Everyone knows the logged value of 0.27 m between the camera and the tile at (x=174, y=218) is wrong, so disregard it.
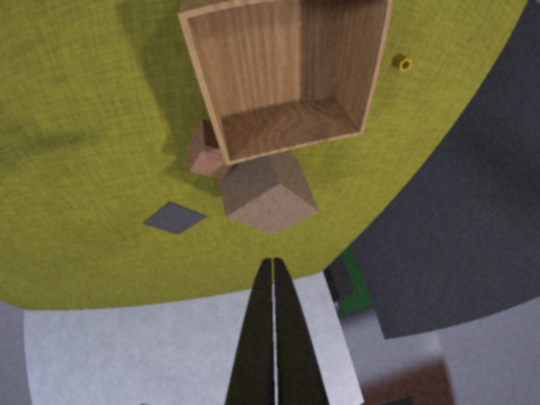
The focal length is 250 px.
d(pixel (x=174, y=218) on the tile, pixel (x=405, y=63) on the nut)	0.358 m
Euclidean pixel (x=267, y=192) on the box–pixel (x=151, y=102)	0.129 m
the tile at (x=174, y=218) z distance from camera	0.347 m
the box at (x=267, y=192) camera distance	0.212 m
